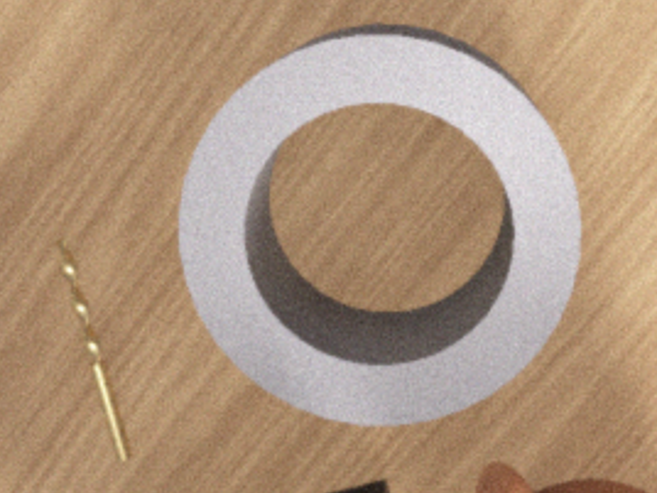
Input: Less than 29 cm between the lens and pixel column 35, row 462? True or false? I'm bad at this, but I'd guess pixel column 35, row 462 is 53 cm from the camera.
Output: False.
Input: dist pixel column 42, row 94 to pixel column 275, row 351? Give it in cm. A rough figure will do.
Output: Approximately 12 cm.
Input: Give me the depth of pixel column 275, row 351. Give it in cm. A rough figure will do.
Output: Approximately 32 cm.
